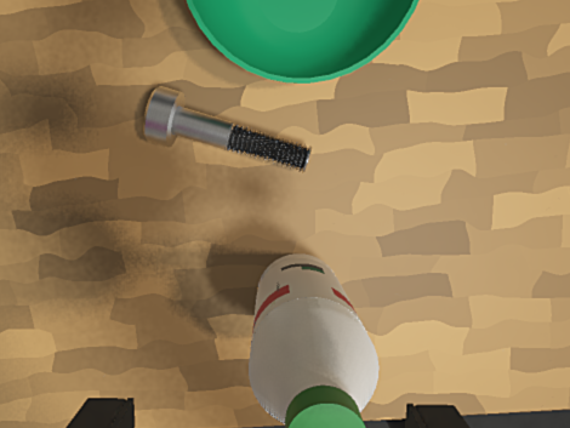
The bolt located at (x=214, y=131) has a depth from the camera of 289 millimetres.
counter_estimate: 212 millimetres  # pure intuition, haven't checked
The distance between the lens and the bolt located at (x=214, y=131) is 289 millimetres.
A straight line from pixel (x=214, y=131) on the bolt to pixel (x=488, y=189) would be 203 millimetres long.
